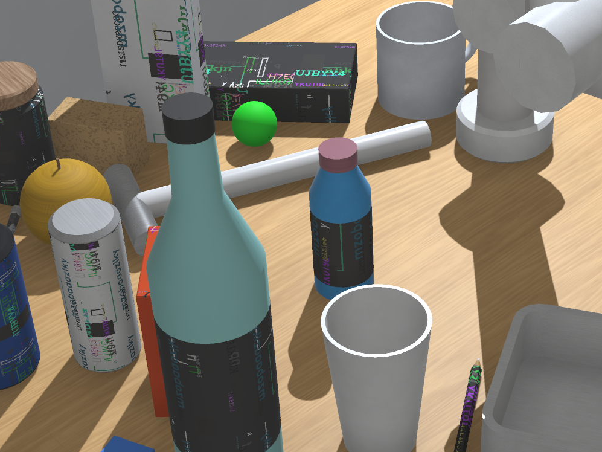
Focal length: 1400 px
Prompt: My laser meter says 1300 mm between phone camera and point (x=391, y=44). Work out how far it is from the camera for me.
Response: 1300 mm.

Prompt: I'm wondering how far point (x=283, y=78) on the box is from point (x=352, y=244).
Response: 293 mm.

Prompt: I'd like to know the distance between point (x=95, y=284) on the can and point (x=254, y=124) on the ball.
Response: 319 mm.

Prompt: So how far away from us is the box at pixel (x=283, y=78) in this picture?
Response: 1336 mm.

